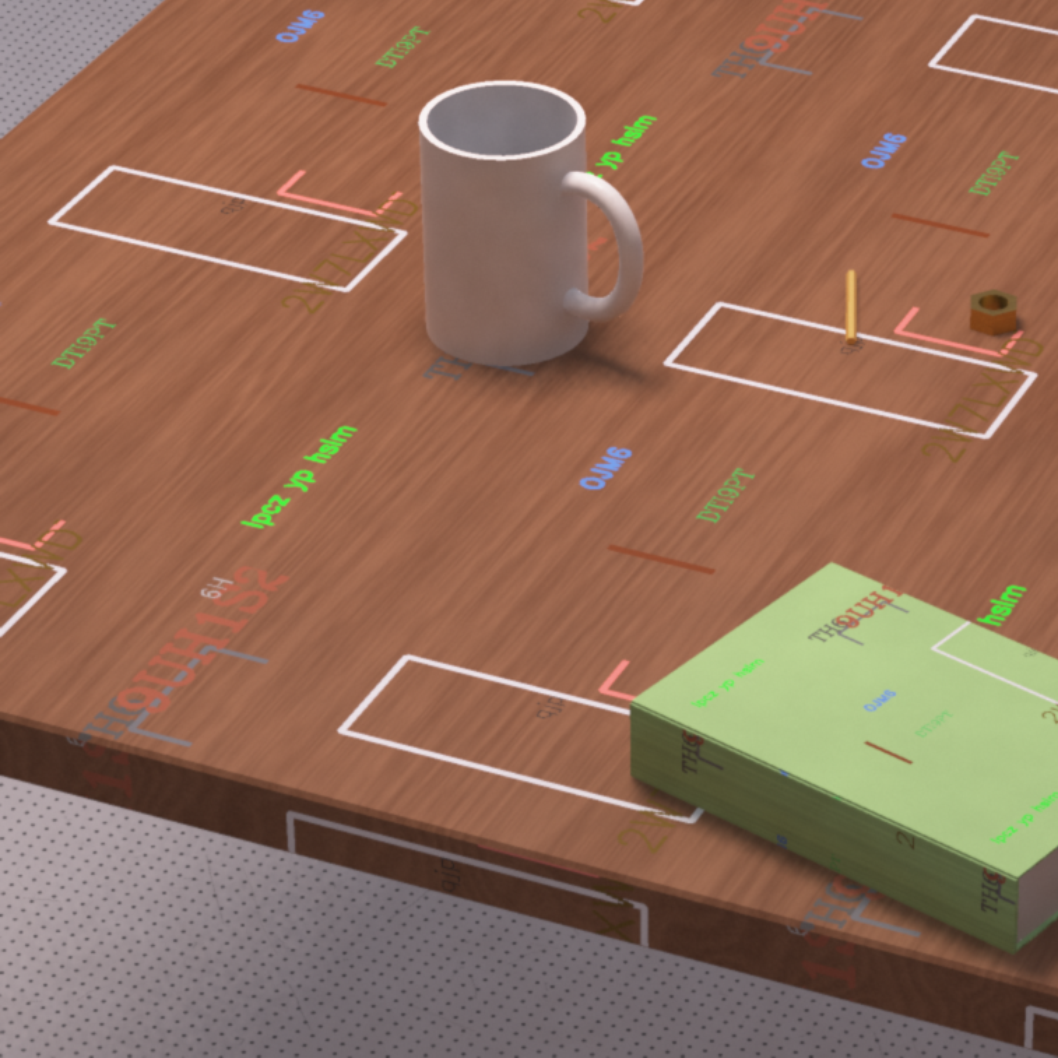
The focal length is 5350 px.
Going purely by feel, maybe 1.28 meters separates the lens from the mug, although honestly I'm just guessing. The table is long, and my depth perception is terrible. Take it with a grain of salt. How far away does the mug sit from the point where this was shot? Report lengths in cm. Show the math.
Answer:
Real size ≈ 9.0 cm
Edge pixels: (422, 226), (633, 218)
Size in pixels = √((633 − 422)² + (226 − 218)²) = 211 px
Distance = focal length × real size / size in pixels = 5350 × 9.0 / 211 = 228.2 cm
